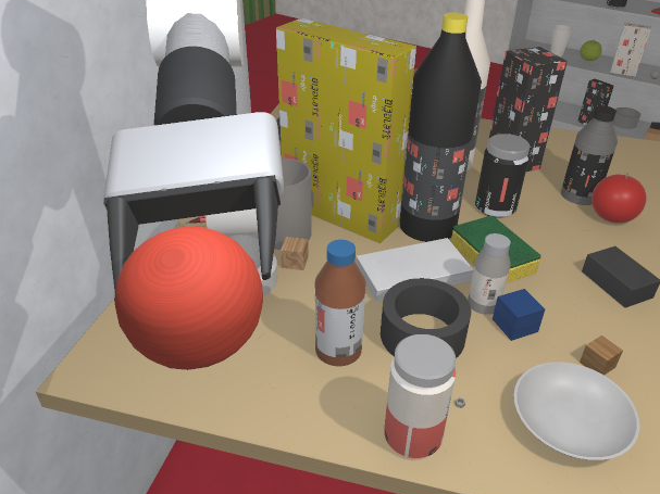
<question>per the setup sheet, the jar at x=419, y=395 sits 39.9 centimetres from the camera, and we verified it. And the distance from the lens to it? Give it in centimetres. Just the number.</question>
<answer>39.9</answer>
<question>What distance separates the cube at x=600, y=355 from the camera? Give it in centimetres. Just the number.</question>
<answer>50</answer>
